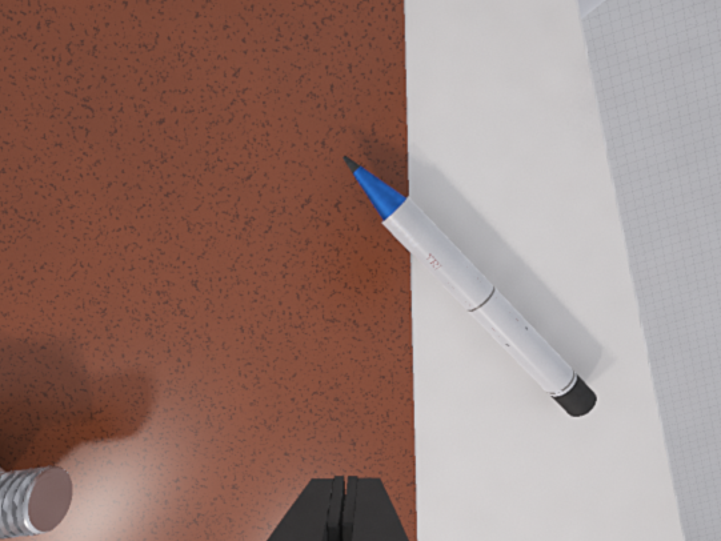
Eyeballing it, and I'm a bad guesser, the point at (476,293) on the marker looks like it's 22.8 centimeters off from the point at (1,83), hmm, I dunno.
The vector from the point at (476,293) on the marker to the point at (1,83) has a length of 20.5 centimeters.
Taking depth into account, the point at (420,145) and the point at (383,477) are 15.4 centimeters apart.
